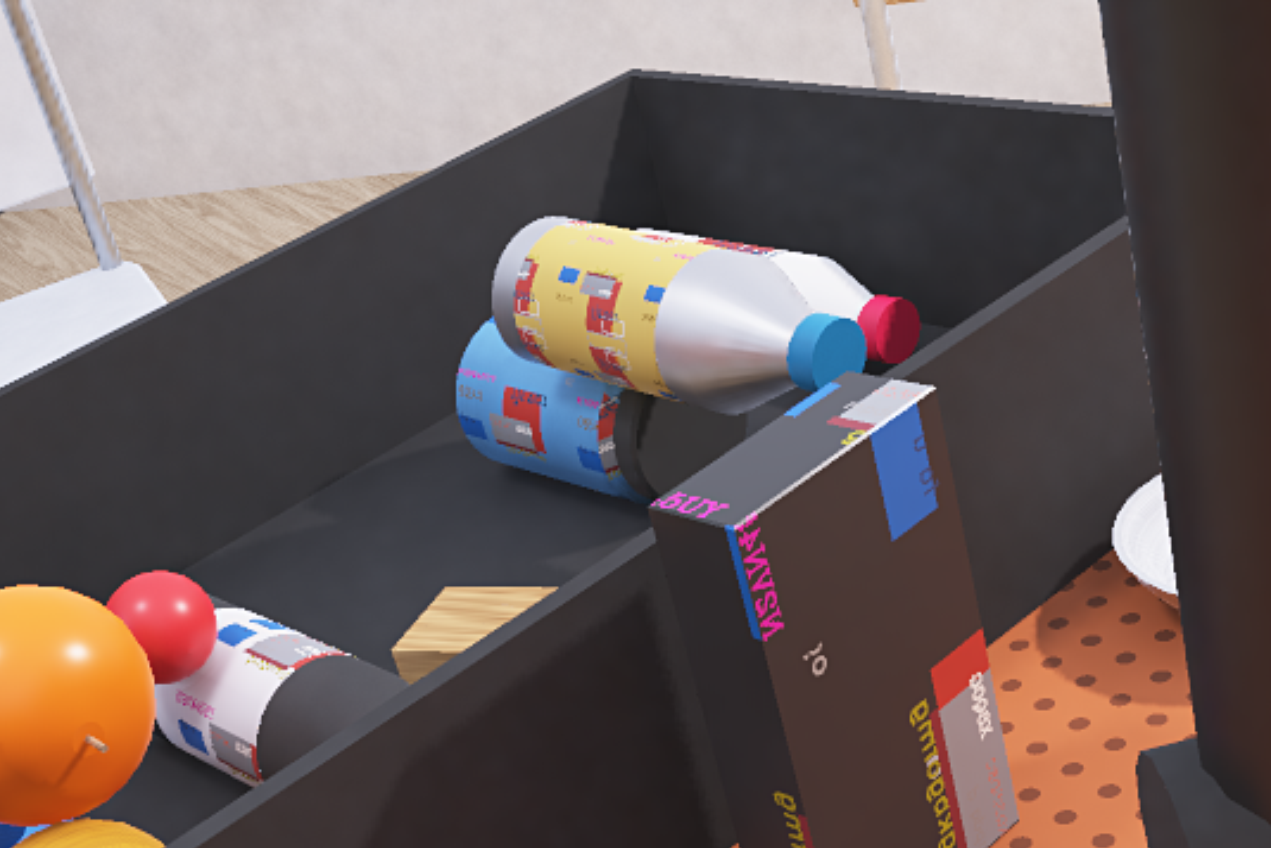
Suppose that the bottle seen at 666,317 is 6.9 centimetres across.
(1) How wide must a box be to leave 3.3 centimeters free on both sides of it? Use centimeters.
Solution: That comes to 13.5 centimeters.
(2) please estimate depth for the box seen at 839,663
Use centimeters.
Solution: 73.2 centimeters from the camera.
